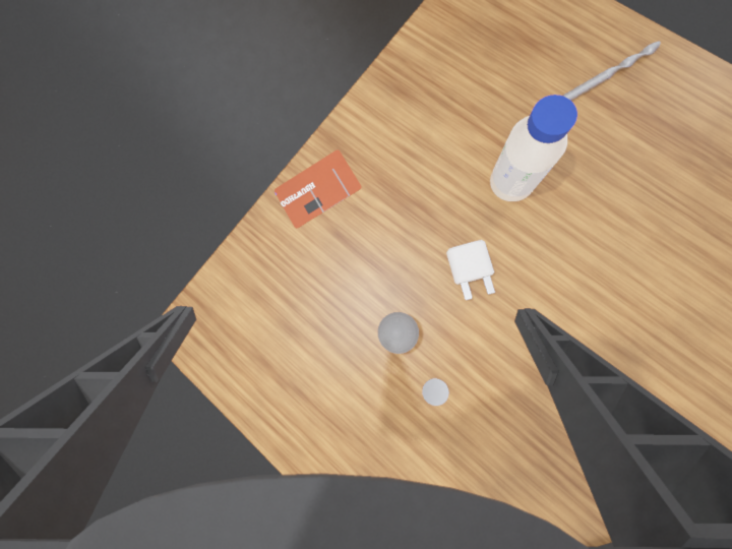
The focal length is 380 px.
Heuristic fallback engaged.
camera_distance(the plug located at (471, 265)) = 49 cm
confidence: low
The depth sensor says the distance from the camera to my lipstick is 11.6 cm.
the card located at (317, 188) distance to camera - 41.4 cm
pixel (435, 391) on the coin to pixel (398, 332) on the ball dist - 7.7 cm
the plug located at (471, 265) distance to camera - 36 cm
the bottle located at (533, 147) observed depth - 28.4 cm
